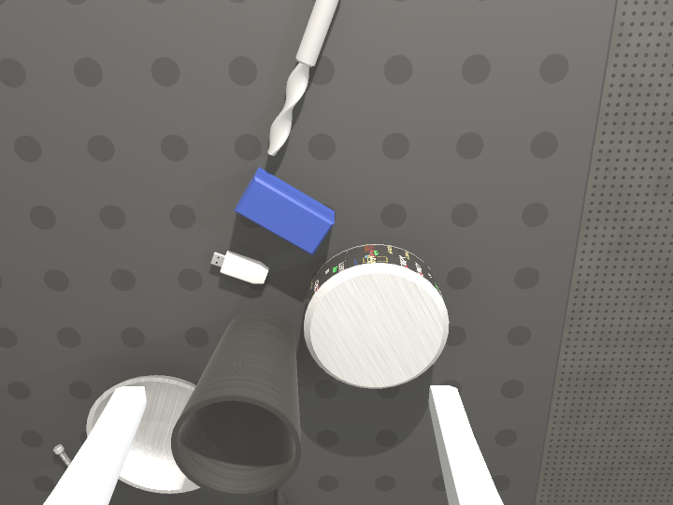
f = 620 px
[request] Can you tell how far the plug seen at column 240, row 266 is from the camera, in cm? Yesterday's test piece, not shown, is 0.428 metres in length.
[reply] Roughly 37.3 cm.
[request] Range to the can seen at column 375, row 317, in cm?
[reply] The camera is 35.4 cm from the can seen at column 375, row 317.
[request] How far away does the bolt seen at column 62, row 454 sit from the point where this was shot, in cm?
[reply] It's about 43.7 cm away.
